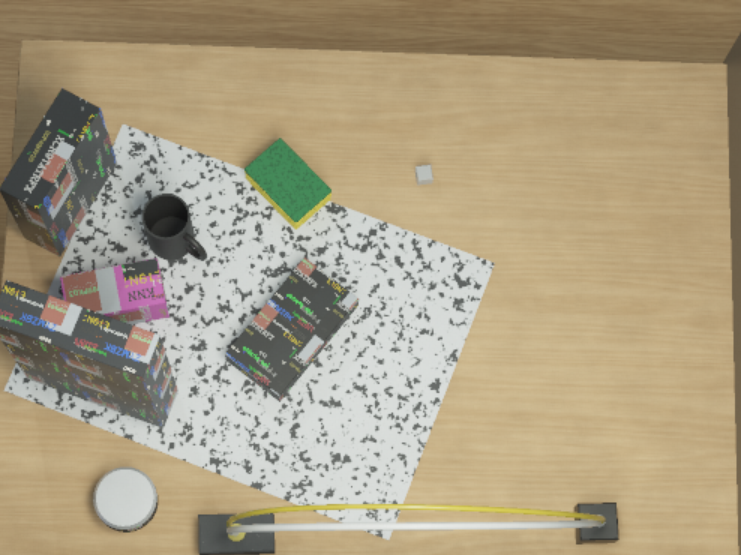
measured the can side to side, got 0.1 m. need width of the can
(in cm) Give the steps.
True span ≈ 10.0 cm (from the question)
No estimate is needed, so the answer is 10.0 cm.
